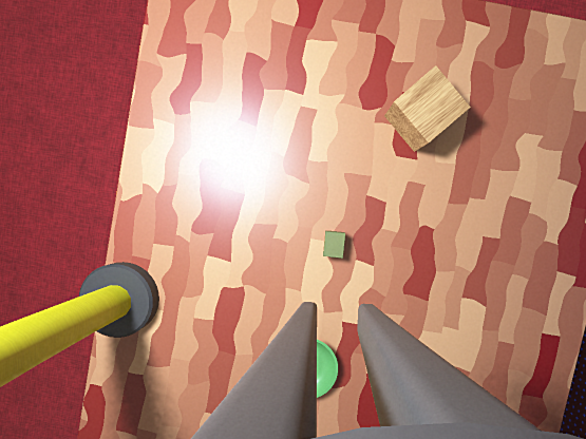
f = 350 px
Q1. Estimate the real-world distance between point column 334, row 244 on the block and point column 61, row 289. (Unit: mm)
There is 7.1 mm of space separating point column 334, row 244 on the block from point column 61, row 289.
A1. About 1216 mm, going by the photo. Is 7.1 mm a typo?

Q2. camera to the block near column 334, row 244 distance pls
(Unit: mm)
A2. 401 mm

